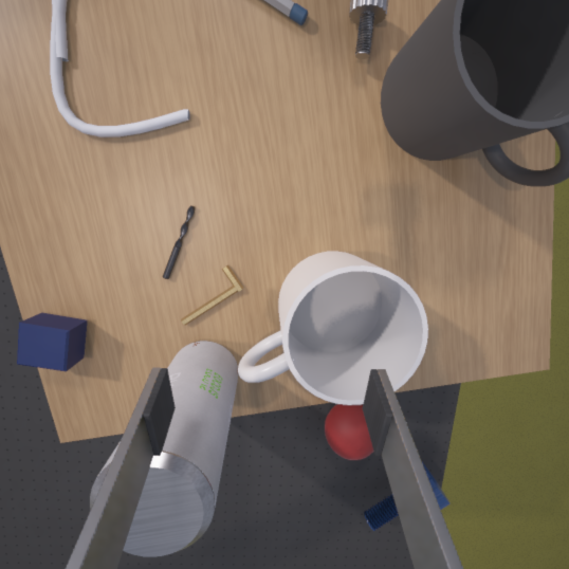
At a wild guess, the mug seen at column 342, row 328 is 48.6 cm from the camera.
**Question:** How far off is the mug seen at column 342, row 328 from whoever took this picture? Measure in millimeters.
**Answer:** 268 mm

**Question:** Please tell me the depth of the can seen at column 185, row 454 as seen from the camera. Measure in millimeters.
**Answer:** 145 mm

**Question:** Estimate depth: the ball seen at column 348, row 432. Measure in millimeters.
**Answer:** 248 mm

